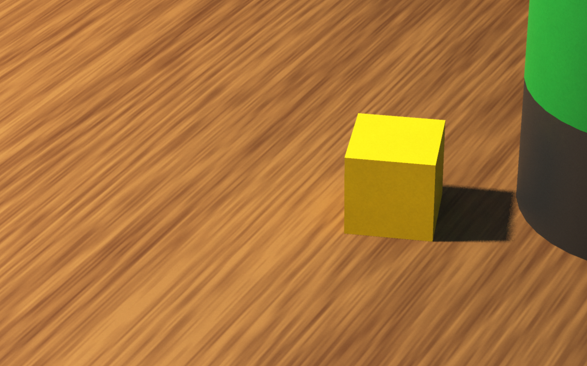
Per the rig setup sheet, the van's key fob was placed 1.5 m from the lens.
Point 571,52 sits 0.438 m from the camera.
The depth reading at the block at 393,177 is 0.464 m.
